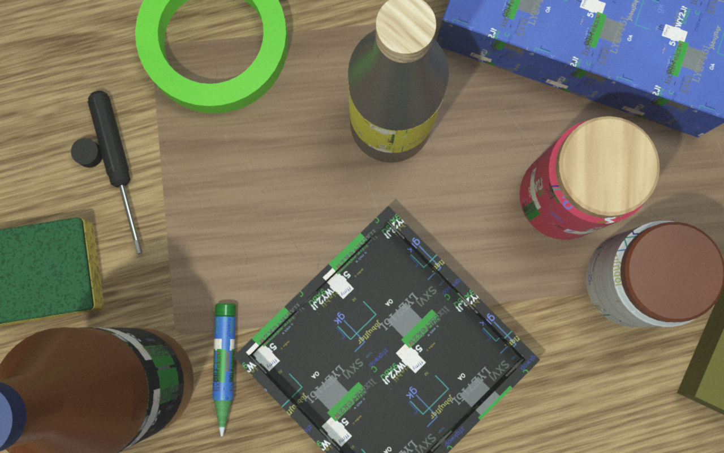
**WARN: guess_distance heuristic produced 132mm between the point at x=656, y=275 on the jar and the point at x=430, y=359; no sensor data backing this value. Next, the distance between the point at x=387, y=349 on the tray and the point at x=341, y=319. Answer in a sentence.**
The vector from the point at x=387, y=349 on the tray to the point at x=341, y=319 has a length of 39mm.

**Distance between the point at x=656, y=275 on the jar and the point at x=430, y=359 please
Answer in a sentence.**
Taking depth into account, the point at x=656, y=275 on the jar and the point at x=430, y=359 are 174mm apart.

